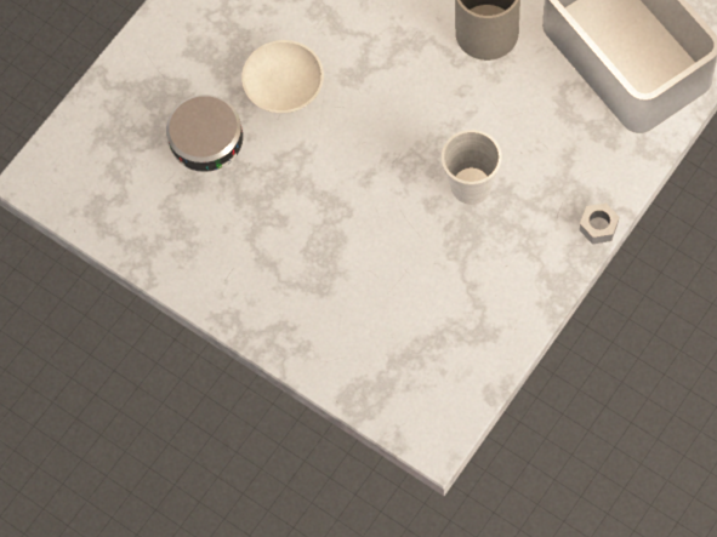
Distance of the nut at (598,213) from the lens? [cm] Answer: 236 centimetres.
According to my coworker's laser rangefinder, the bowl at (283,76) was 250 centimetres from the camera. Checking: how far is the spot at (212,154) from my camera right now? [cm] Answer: 243 centimetres.
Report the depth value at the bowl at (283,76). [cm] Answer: 250 centimetres.
